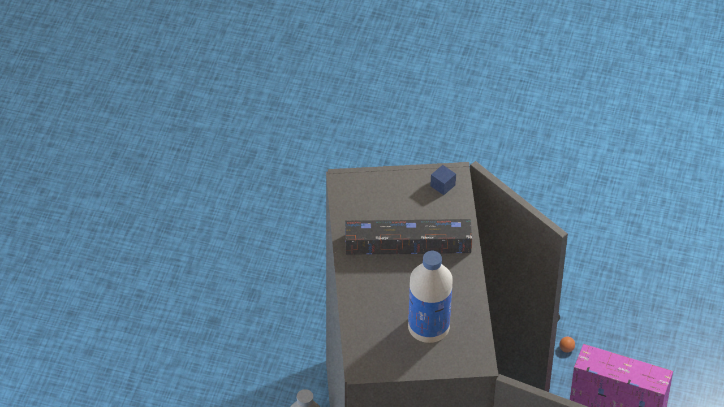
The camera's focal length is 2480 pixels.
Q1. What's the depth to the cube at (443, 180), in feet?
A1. approximately 14 feet

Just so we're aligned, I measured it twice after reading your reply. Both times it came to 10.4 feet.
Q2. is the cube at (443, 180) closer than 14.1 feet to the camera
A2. yes

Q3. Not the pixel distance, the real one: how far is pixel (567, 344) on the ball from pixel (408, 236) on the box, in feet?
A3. approximately 1.7 feet

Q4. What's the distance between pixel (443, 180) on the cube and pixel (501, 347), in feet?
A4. approximately 1.2 feet

